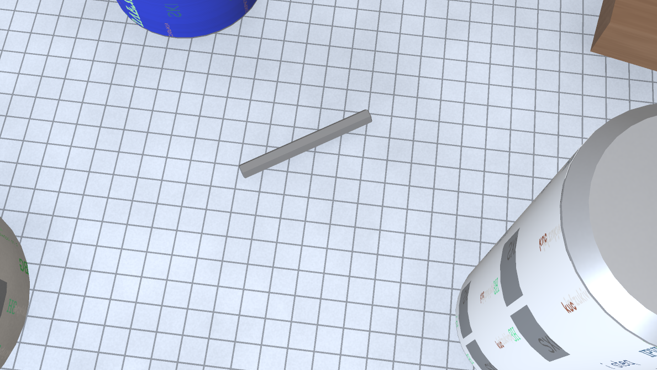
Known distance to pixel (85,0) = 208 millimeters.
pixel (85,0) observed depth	208 millimeters
